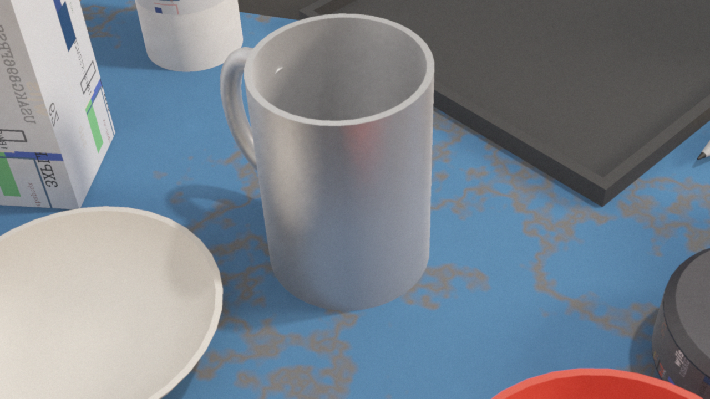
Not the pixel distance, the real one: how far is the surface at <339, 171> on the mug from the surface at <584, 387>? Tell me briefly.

Just about 12.3cm.

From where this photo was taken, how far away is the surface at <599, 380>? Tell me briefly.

Roughly 34.5cm.

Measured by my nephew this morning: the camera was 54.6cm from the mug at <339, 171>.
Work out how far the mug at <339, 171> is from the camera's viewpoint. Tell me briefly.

54.6cm.

